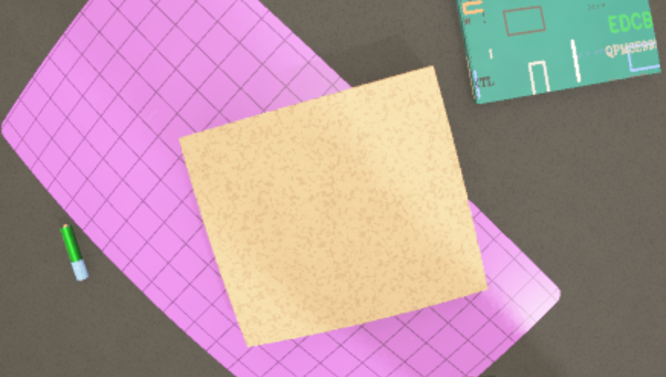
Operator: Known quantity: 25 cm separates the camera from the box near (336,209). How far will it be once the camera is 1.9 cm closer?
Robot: 23.1 cm
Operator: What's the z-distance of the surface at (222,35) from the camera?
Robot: ~26.1 cm
